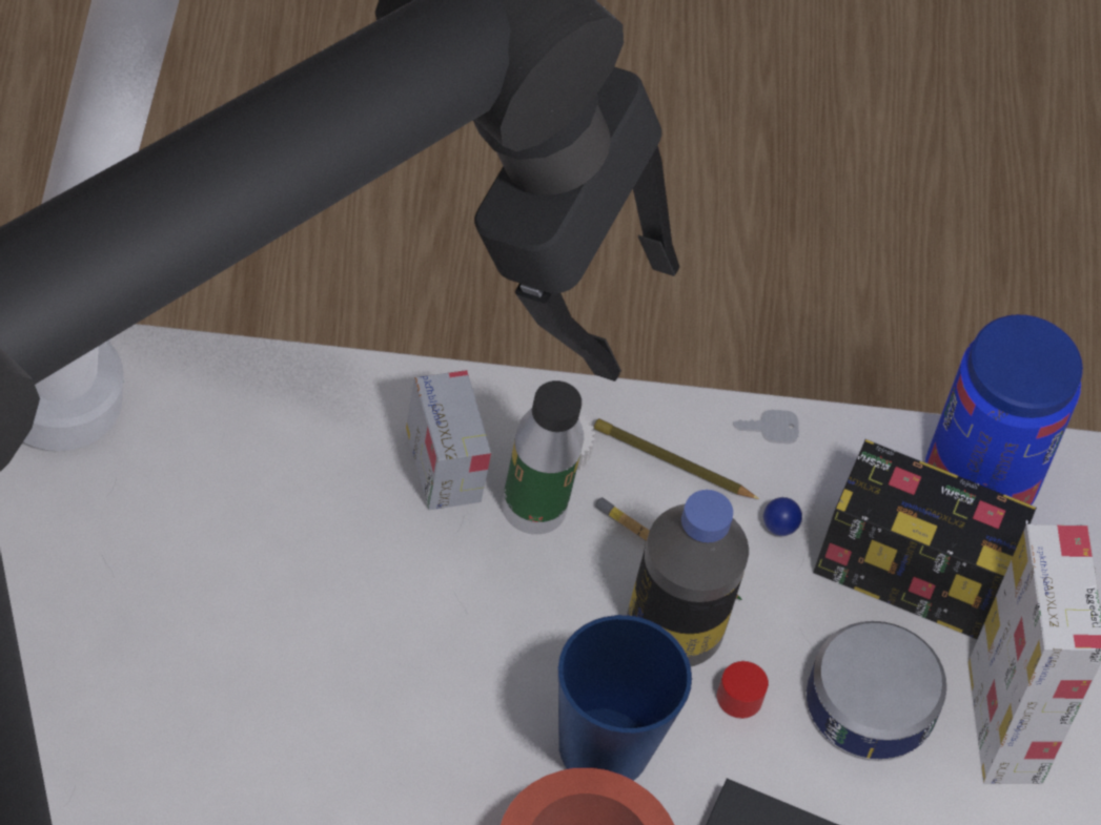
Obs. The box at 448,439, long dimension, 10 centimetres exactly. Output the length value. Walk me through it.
Physical size = 10.0 cm (as stated)
There's nothing to calculate: the length is 10.0 cm.
